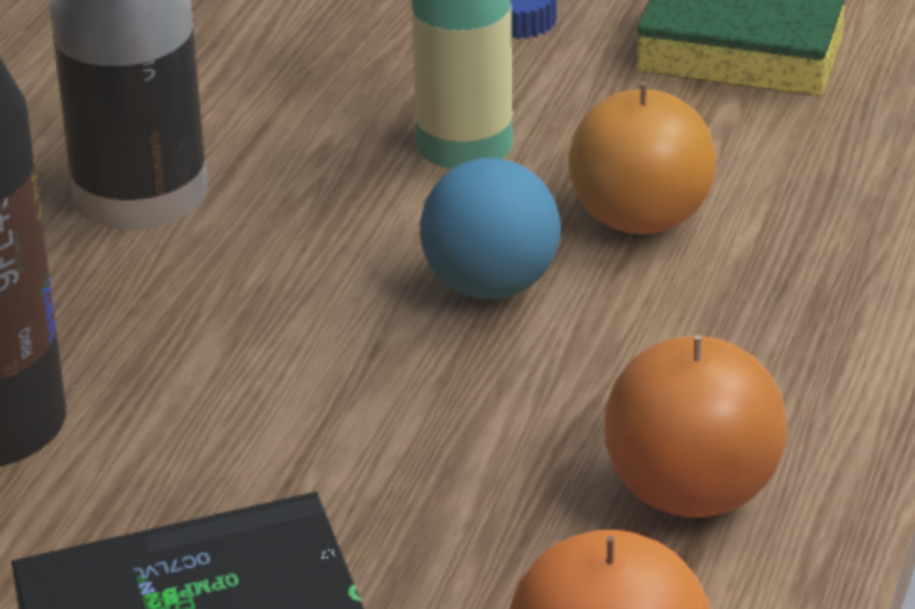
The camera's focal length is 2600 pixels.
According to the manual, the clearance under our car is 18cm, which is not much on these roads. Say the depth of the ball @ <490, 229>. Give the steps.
Real span ≈ 5.5 cm
Opposite edges: (420, 228), (559, 228)
Apparent span = 559 - 420 = 139 px
Distance from the camera = focal length · real span / apparent span = 2600 · 5.5 / 139 = 102.9 cm
